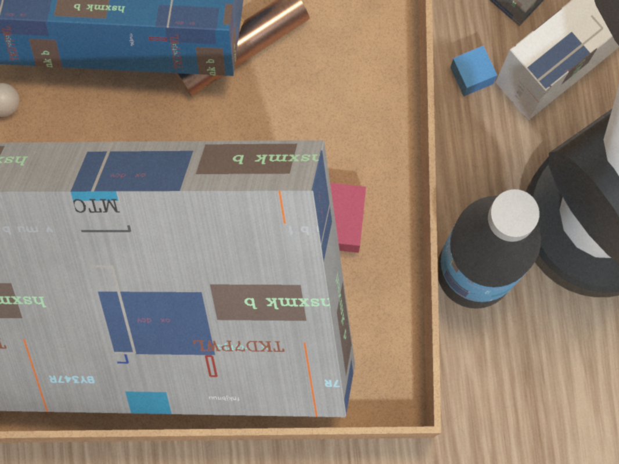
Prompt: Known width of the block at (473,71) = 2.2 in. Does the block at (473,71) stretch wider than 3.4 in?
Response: no

